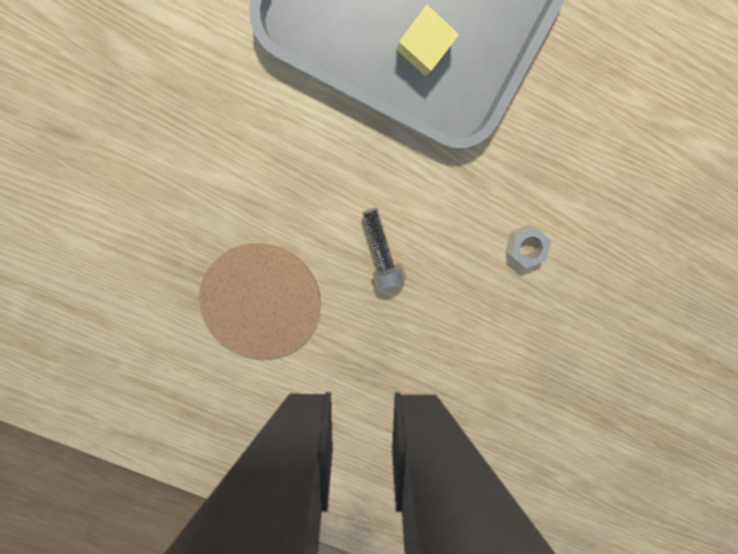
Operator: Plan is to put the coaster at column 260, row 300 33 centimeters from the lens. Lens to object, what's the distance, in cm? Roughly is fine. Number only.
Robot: 34
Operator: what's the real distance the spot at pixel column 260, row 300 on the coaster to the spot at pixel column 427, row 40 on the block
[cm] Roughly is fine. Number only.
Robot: 21
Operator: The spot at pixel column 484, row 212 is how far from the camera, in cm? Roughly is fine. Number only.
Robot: 33
